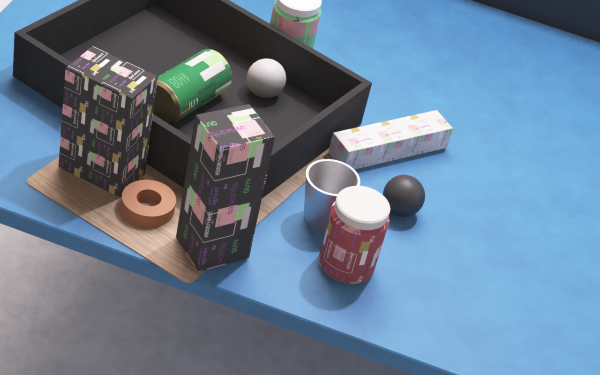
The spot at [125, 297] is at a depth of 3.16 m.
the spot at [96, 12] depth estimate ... 2.47 m
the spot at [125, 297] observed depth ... 3.16 m
